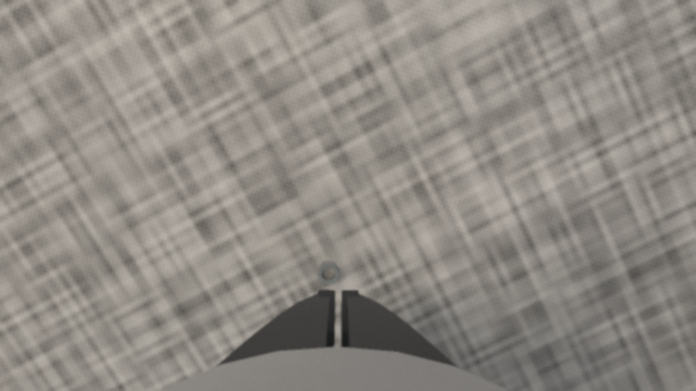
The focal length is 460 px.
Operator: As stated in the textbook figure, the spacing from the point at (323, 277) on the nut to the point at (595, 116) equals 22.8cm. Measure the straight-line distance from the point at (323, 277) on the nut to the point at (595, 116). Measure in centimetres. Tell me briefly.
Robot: I get 22.8 centimeters.
